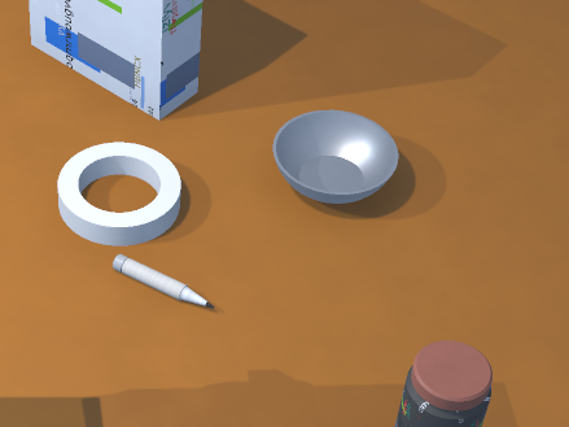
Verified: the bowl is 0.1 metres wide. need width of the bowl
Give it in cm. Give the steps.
Physical span ≈ 10.0 cm (given)
There's nothing to calculate: the width is 10.0 cm.
